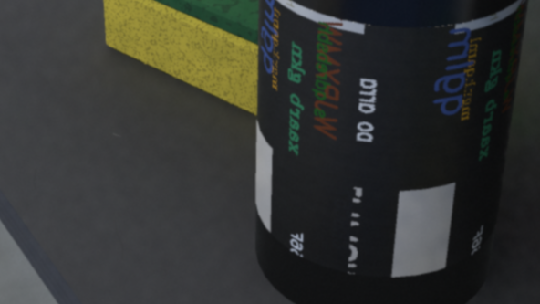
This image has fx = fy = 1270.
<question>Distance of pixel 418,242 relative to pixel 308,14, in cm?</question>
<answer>Around 5.9 centimetres.</answer>
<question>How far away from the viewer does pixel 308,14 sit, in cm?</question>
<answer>Around 25.4 centimetres.</answer>
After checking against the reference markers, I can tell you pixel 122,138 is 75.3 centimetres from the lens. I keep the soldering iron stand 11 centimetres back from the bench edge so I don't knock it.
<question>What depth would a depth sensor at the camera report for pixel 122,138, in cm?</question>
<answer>75.3 centimetres.</answer>
